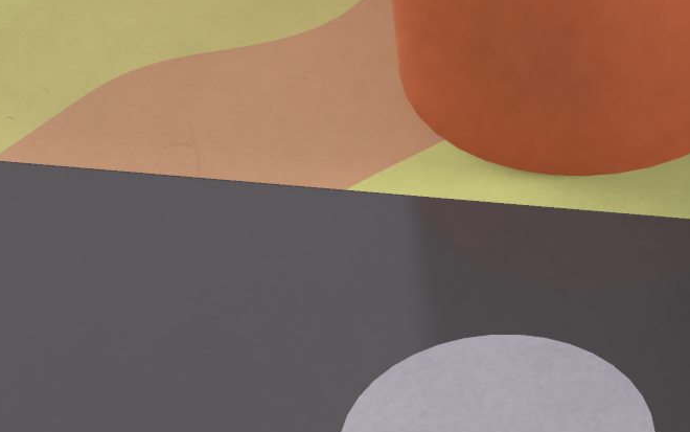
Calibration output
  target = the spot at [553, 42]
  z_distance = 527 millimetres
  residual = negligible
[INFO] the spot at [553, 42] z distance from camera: 527 millimetres.
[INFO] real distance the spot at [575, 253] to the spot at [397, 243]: 24 millimetres.
